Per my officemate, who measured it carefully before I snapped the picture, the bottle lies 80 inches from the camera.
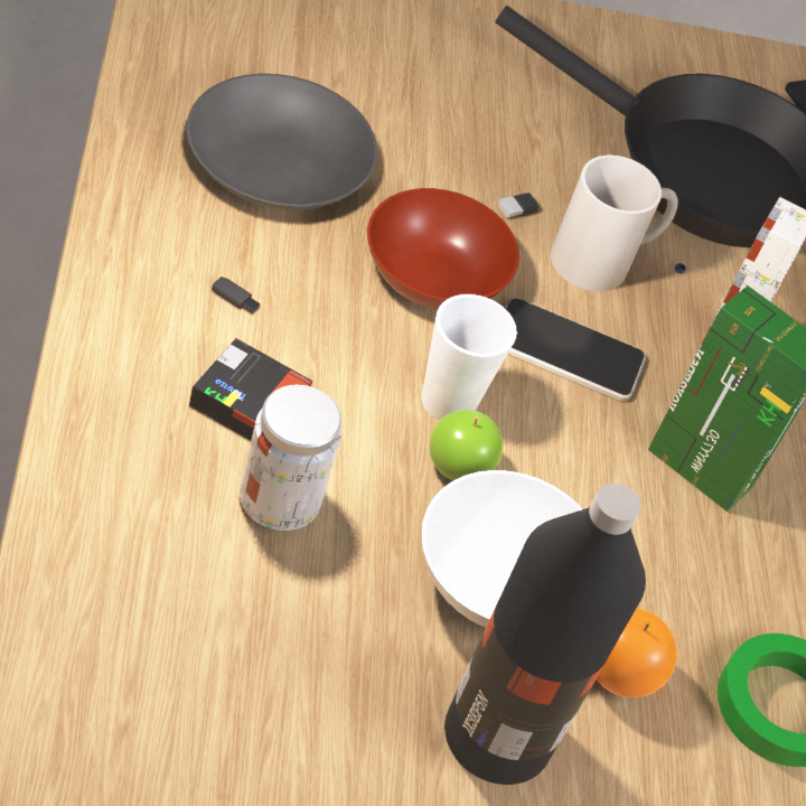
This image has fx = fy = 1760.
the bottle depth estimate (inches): 80
